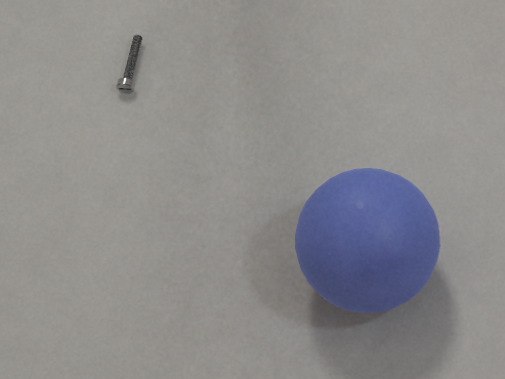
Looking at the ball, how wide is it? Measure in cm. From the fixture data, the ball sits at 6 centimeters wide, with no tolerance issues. 6
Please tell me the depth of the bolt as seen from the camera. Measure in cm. 69
